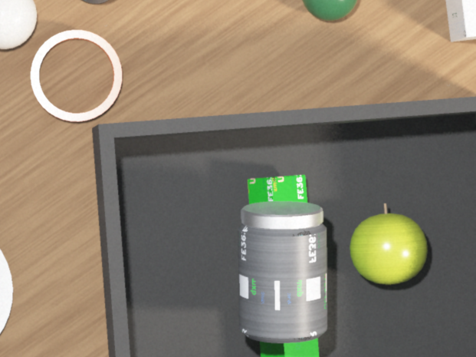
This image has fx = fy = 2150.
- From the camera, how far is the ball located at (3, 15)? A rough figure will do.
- 7 ft or so.
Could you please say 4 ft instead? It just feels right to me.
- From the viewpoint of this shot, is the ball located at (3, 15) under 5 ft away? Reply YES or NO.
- NO
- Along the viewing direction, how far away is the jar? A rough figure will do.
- The depth is 7 ft.
